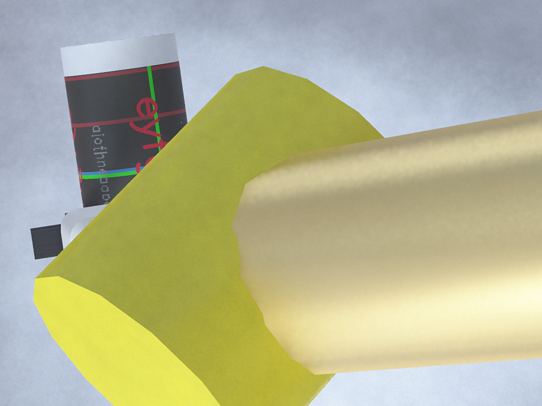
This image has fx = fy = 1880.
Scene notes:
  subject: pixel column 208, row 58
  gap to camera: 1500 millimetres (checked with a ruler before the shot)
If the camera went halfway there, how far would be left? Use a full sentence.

That comes to 750 millimetres.

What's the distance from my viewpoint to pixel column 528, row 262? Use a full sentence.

Pixel column 528, row 262 sits 651 millimetres from the camera.

